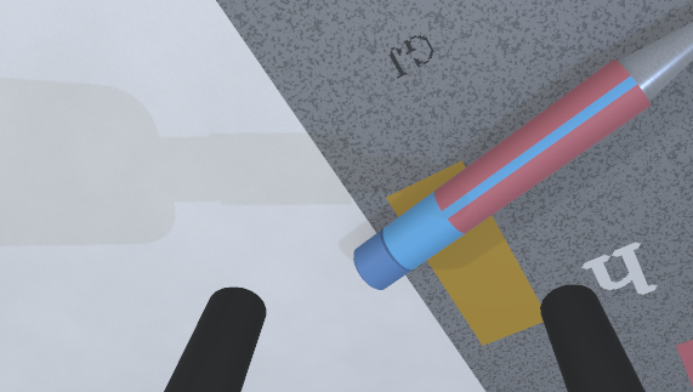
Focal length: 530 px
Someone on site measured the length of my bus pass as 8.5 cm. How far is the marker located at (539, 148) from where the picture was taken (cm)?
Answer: 14.9 cm.
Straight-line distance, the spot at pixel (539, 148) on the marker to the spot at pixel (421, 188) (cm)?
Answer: 4.3 cm.
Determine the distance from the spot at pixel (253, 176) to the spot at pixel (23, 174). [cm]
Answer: 7.5 cm.
